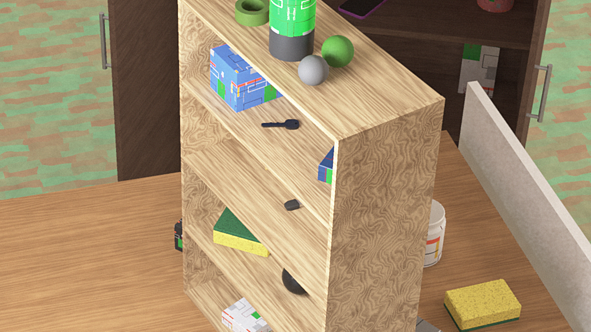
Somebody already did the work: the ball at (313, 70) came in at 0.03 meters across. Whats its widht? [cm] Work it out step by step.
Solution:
Physical size = 3.0 cm (given)
No estimate is needed, so the answer is 3.0 cm.
